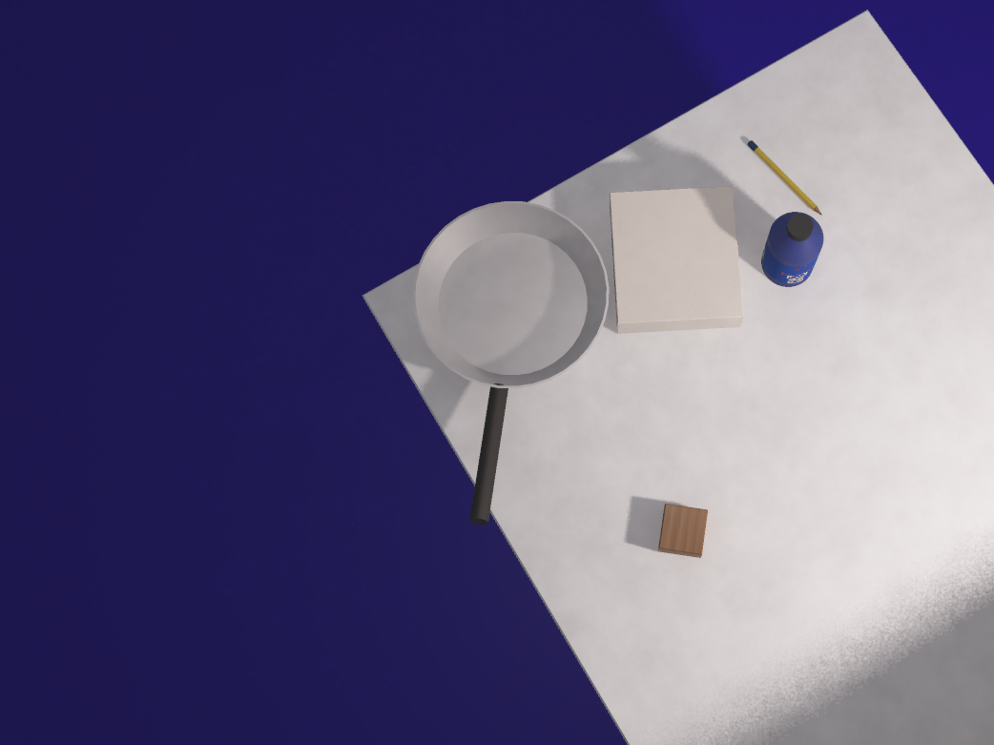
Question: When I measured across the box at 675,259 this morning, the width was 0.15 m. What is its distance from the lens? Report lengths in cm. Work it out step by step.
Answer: Actual size = 15.0 cm, as given
Edges: (614, 263), (737, 256)
Apparent size = √((737 - 614)² + (263 - 256)²) = 123 px
Focal length ≈ 1530 px
Depth = focal length · actual size / apparent size = 1530 · 15.0 / 123 = 186.6 cm
